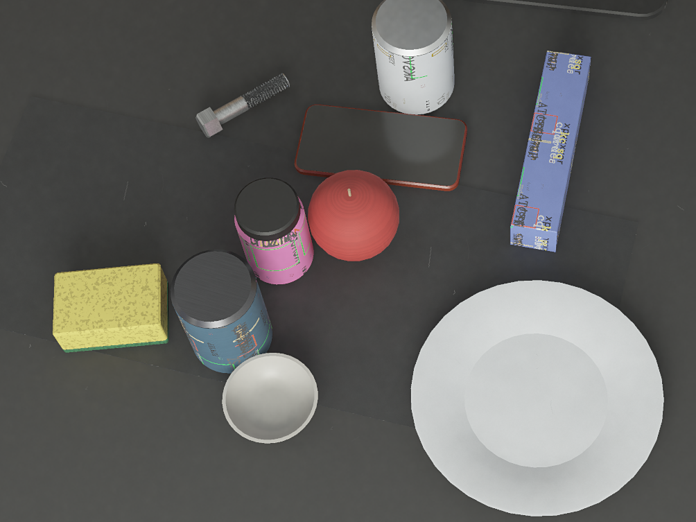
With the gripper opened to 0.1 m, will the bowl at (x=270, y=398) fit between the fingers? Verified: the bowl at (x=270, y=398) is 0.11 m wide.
No
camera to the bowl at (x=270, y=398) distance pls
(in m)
1.78 m
